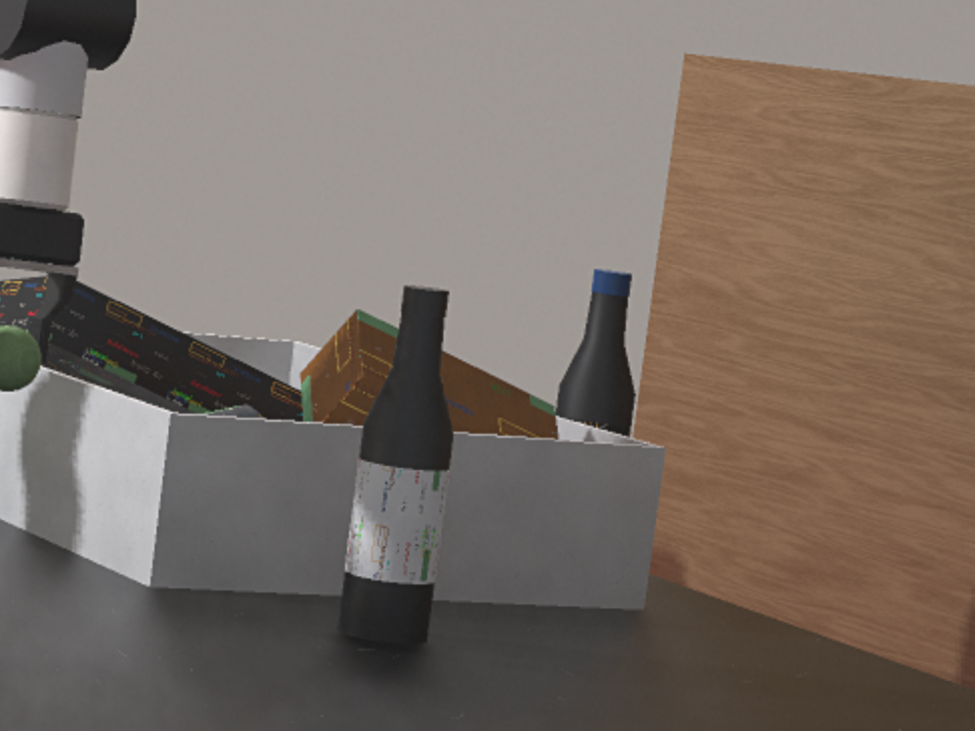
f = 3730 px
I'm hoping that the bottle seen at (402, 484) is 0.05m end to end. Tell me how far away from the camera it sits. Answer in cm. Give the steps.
Actual size ≈ 23.3 cm
Opposite edges: (381, 641), (426, 287)
Size in pixels = √((426 - 381)² + (641 - 287)²) = 357 px
Distance from the camera = focal length · actual size / size in pixels = 3730 · 23.3 / 357 = 243.4 cm
